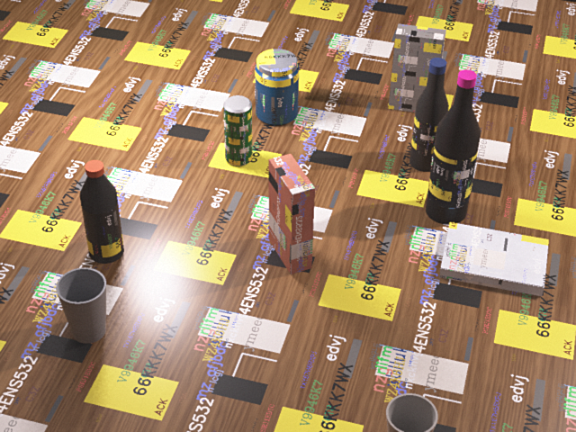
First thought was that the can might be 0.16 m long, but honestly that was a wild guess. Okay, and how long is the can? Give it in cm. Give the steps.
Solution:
Distance ≈ 194.4 cm
Endpoints: (237, 95), (238, 165)
Size in pixels = √((238 − 237)² + (165 − 95)²) = 70 px
Focal length ≈ 1030 px
Real size = distance × size in pixels / focal length = 194.4 × 70 / 1030 = 13.2 cm
